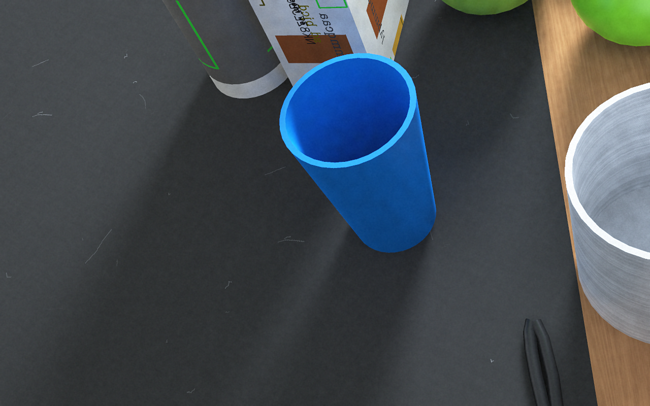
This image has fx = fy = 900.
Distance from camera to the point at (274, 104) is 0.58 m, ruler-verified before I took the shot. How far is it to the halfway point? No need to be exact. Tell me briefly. That comes to 0.29 m.
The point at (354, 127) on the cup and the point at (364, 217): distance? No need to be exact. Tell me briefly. I get 0.05 m.
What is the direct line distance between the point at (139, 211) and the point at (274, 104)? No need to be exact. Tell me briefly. I get 0.11 m.
